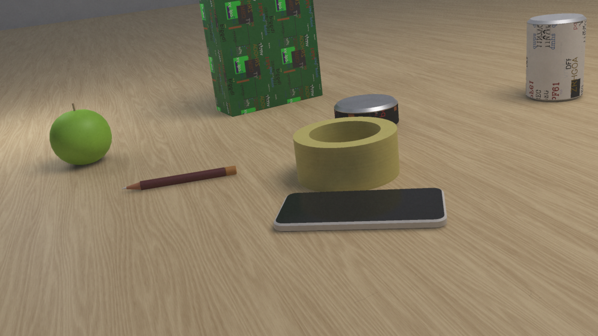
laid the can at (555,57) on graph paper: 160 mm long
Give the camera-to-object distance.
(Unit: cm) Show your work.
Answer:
True size ~ 16.0 cm, as given
Endpoints: (555, 102), (556, 14)
Size in the image = sqrt((556 - 555)**2 + (102 - 14)**2) = 88 px
Focal length ~ 600 px
Depth = focal length * true size / size in the image = 600 * 16.0 / 88 = 109.1 cm
